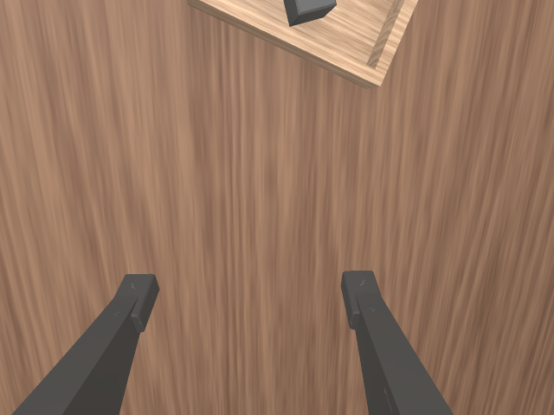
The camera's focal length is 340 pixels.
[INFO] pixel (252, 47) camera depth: 0.215m.
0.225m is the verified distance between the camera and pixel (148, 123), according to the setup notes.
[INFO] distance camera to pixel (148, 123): 0.225m.
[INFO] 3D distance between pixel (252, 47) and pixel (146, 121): 0.086m.
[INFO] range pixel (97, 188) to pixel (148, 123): 0.057m.
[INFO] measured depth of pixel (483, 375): 0.337m.
